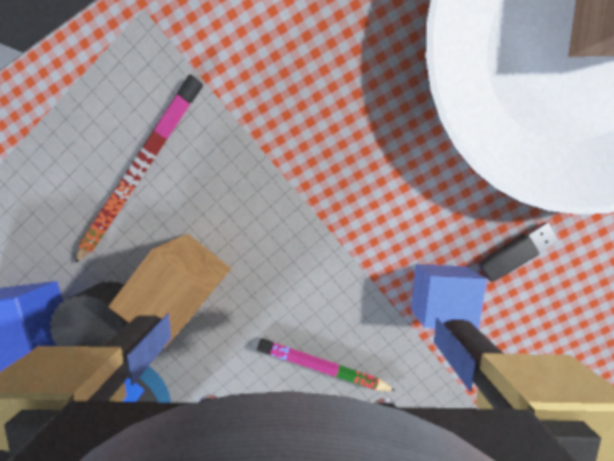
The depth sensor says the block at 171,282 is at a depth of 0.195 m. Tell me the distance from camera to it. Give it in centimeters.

19.5 cm

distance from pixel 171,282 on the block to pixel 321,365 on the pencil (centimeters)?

around 11.9 cm

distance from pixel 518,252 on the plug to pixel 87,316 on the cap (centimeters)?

around 27 cm

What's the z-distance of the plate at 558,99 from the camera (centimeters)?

around 23.2 cm

